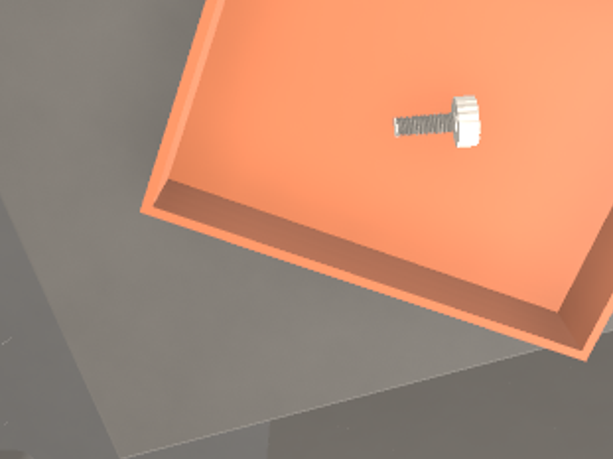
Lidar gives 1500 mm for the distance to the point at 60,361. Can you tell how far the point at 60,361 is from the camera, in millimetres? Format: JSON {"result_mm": 1500}
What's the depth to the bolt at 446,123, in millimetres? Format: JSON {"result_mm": 466}
